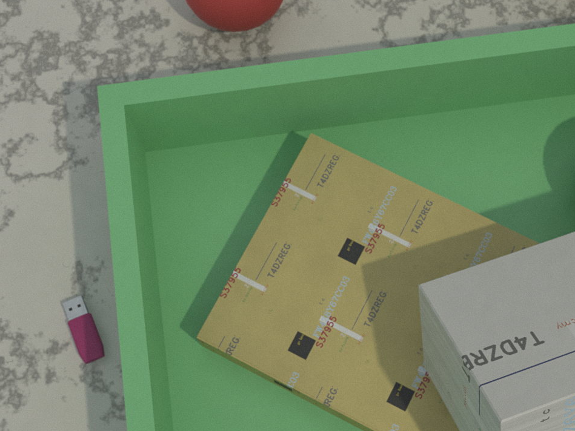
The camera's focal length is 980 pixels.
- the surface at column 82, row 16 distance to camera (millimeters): 644
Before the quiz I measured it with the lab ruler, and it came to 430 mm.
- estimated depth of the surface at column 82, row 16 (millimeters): 430
